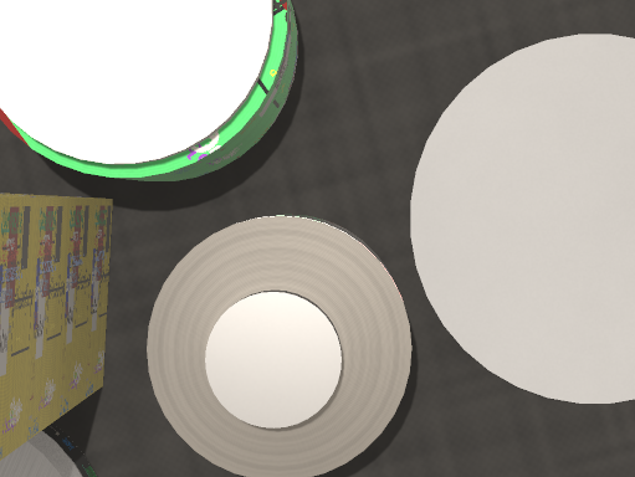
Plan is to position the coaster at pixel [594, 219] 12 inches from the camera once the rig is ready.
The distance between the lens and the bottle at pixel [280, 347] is 24.7 inches.
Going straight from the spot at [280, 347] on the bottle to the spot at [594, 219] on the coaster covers 7 inches.
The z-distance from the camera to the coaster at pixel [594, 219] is 30.7 inches.
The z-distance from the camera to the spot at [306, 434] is 25.8 inches.
